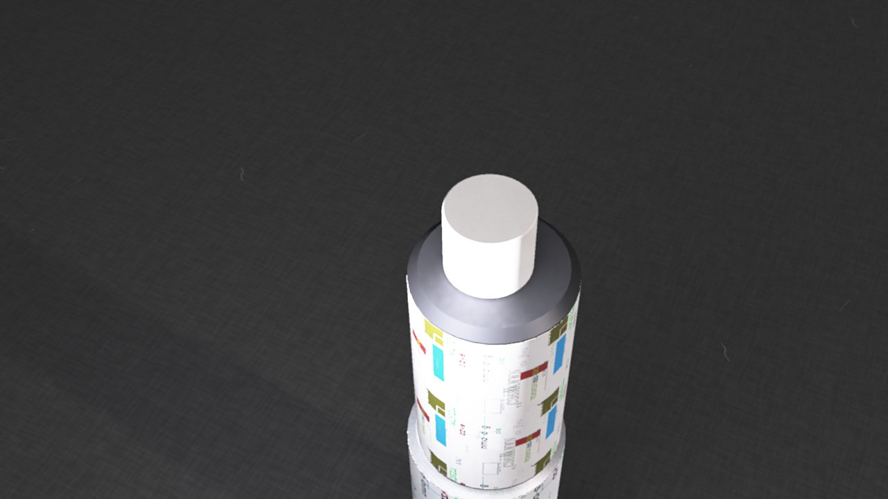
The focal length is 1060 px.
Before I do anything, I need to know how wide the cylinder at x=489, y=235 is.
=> About 3.3 centimetres.
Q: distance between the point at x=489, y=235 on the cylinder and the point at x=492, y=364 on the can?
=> About 5.3 centimetres.
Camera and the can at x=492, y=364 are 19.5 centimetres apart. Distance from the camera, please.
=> 19.5 centimetres.
